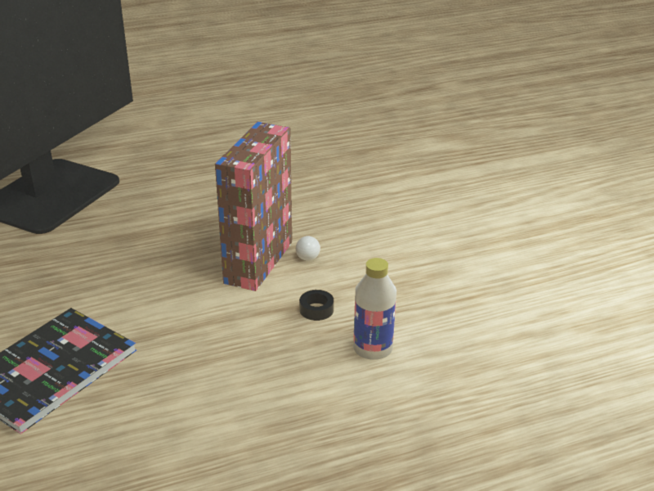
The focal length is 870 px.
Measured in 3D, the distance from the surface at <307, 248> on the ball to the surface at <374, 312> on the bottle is 256 mm.
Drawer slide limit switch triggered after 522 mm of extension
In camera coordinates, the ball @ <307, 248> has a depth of 1396 mm.
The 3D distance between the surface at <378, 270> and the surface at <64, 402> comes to 449 mm.
